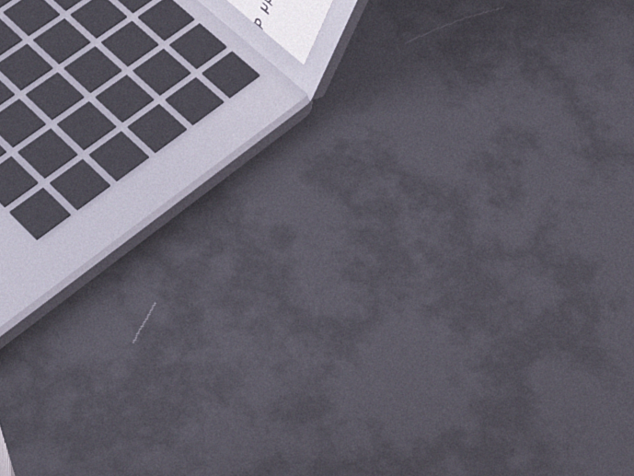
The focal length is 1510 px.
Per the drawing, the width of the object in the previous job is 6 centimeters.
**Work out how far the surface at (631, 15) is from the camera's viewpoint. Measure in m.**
0.63

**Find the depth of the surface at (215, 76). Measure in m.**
0.586

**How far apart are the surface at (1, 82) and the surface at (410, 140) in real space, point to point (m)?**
0.16

